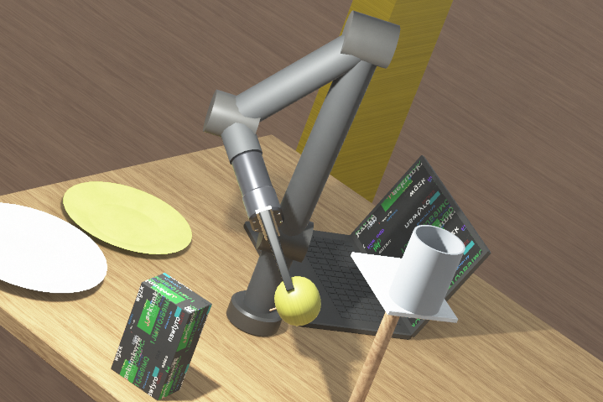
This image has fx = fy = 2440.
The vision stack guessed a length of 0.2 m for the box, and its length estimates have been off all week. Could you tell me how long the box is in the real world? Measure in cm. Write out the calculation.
Depth ≈ 365.8 cm
Edge pixels: (140, 389), (180, 283)
Span in pixels = √((180 − 140)² + (389 − 283)²) = 113 px
Real span = depth × span in pixels ÷ focal length = 365.8 × 113 ÷ 2440 = 16.9 cm
